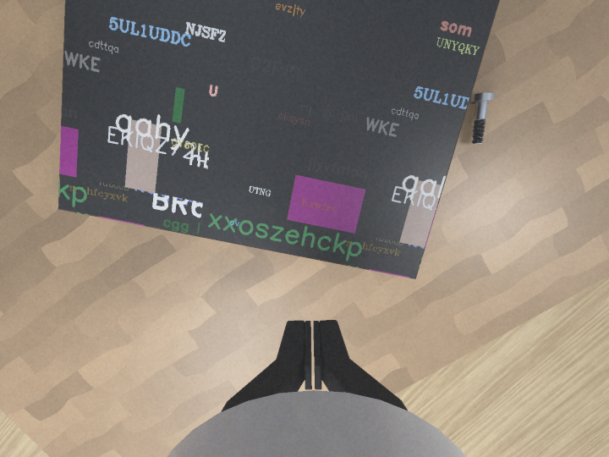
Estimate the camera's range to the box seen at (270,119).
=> Around 127 millimetres.
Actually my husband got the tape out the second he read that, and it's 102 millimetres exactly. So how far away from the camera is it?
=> 102 millimetres.
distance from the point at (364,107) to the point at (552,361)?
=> Around 170 millimetres.
